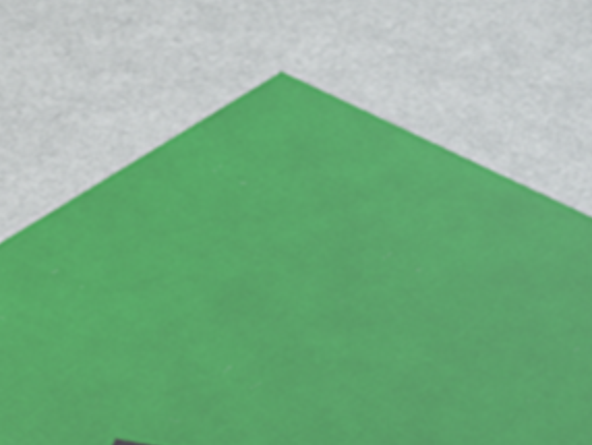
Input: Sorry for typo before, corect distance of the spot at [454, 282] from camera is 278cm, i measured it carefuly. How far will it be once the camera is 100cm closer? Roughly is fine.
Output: 178cm
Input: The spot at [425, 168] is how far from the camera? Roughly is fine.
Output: approximately 297cm
